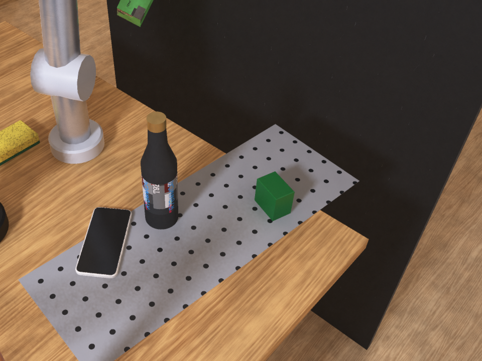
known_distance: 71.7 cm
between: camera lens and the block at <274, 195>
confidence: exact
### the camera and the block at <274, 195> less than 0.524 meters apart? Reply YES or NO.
NO

